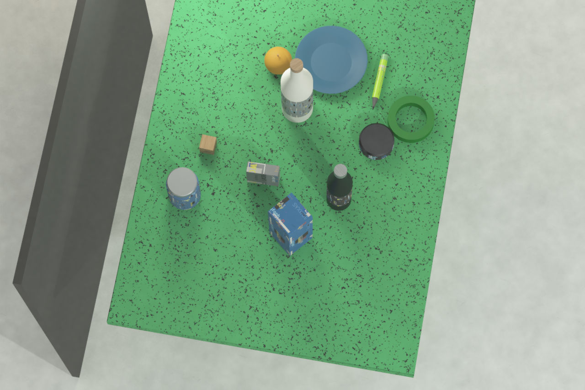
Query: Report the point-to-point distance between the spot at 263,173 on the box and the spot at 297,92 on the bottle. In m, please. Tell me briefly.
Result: Roughly 0.22 m.
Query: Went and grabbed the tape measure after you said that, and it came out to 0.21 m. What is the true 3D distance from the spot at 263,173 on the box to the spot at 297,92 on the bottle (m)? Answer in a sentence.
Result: No need to estimate: it's 0.21 m.
